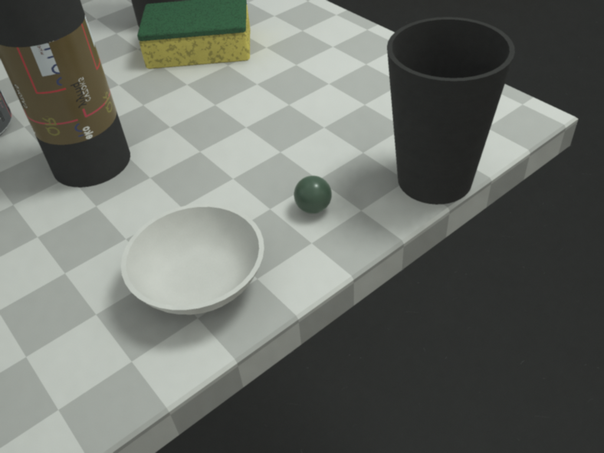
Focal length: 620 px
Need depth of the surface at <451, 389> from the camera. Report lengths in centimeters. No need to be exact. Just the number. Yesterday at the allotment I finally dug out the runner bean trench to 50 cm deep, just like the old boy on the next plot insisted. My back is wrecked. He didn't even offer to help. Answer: 113
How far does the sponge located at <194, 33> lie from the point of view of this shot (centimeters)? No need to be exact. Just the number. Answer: 55
